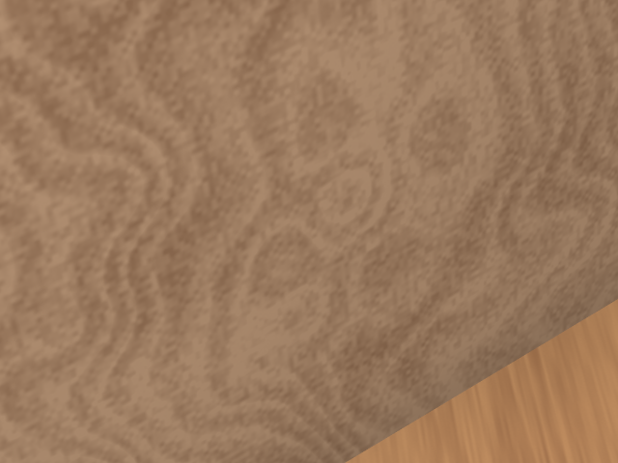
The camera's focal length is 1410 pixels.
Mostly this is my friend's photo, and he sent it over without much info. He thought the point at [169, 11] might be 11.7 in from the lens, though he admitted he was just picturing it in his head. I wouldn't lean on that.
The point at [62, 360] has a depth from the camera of 15.3 in.
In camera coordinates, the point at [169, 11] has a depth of 13.8 in.
